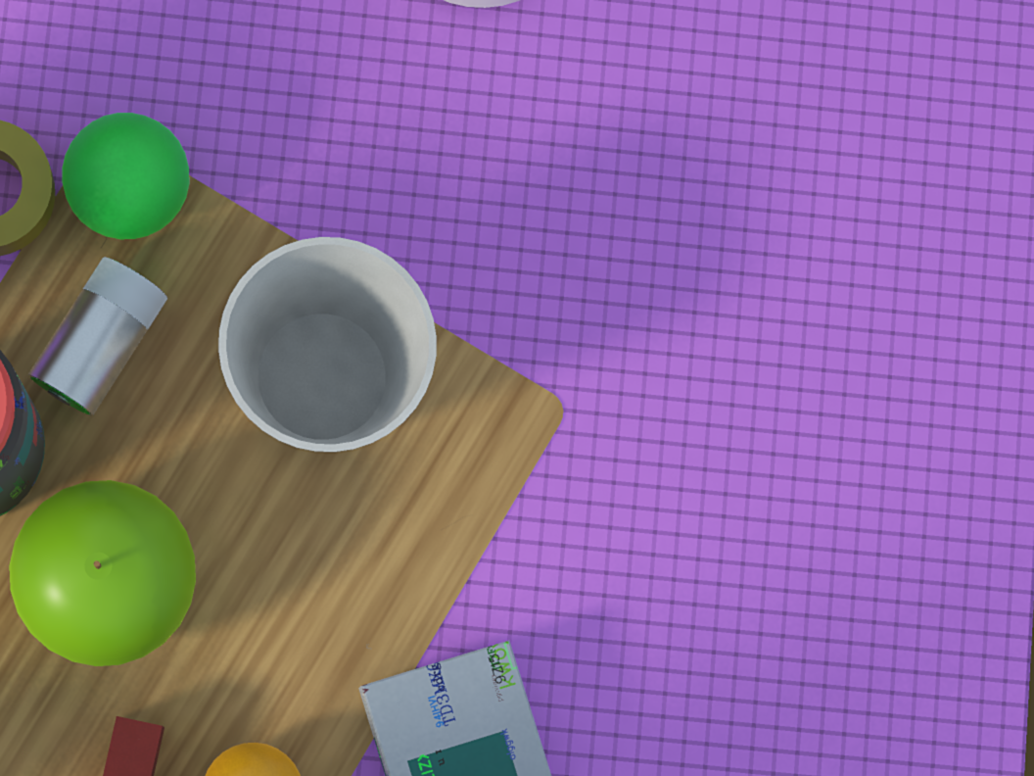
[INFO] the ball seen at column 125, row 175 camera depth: 1.061 meters.
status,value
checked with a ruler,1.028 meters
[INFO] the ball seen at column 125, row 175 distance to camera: 1.028 meters.
